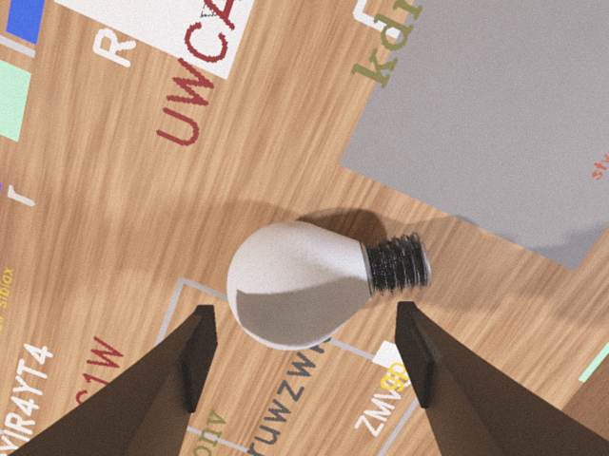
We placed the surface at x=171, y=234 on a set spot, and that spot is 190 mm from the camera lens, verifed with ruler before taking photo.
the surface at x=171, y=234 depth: 190 mm.
